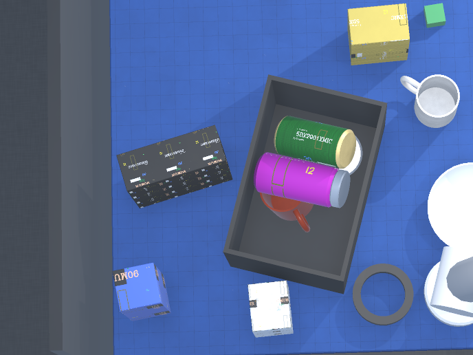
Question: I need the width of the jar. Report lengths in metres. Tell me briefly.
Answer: My estimate is 0.06 metres.

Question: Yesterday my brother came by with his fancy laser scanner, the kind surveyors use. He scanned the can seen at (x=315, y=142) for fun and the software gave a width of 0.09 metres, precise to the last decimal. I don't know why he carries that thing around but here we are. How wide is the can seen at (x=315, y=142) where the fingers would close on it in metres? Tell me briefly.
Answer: 0.09 metres wide.

